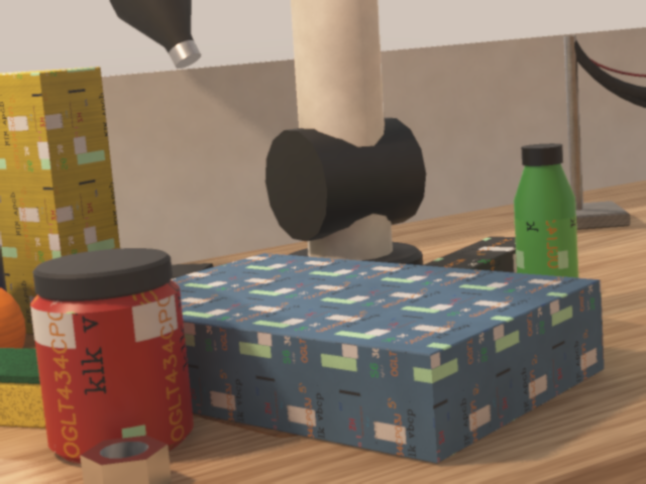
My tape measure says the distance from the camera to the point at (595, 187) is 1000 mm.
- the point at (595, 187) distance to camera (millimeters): 1000
